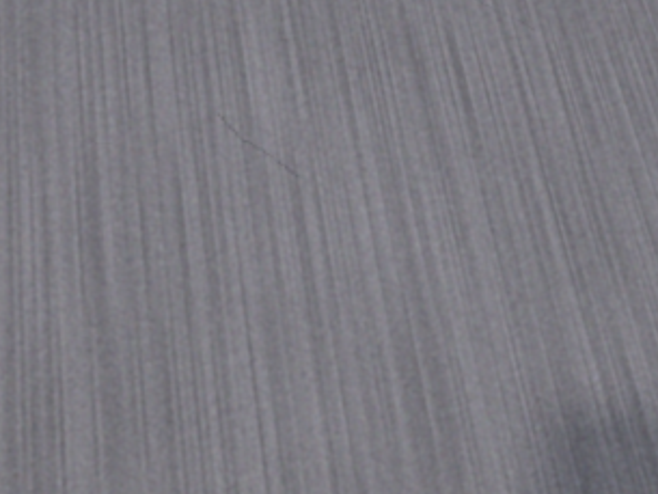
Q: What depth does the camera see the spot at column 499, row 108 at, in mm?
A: It's about 218 millimetres away.
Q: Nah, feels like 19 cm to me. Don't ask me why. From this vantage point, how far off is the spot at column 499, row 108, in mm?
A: It's roughly 218 millimetres from the lens.
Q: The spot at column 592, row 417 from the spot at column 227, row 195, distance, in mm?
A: They're about 72 millimetres apart.
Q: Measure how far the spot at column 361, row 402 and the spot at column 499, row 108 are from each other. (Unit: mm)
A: Straight line: 70 millimetres.
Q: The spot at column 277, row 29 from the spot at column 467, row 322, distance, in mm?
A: About 68 millimetres.
